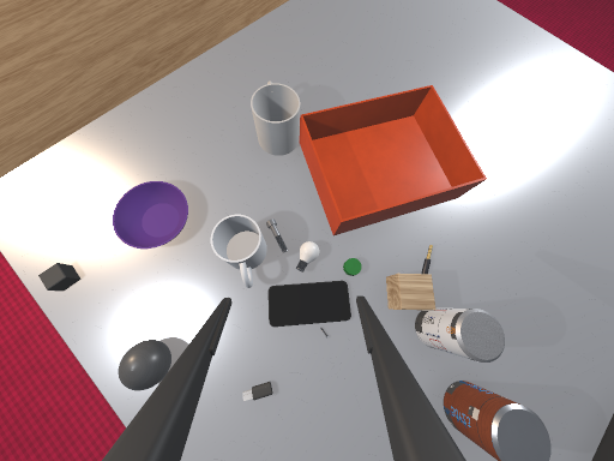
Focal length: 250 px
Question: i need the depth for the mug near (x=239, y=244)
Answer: Estimated at 45.8 centimetres.

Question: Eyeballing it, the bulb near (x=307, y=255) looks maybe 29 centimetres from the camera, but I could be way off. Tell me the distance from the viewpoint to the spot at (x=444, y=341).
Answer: The depth is 35 centimetres.

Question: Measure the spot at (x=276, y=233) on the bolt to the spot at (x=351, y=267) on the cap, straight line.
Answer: Approximately 15.1 centimetres.

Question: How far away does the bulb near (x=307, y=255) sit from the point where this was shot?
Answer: About 42.9 centimetres from the camera.

